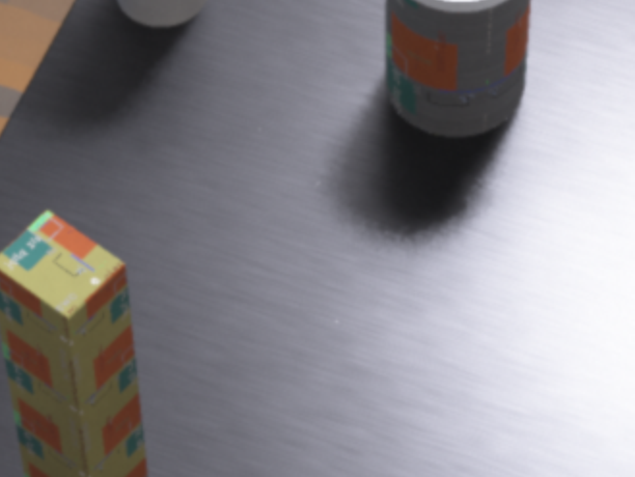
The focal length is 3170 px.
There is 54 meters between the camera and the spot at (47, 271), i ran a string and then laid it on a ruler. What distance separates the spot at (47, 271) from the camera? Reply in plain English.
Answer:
54 meters can't be right. It looks like about 1.37 meters.
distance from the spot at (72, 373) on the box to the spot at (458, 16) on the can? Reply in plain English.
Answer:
Close to 0.3 meters.
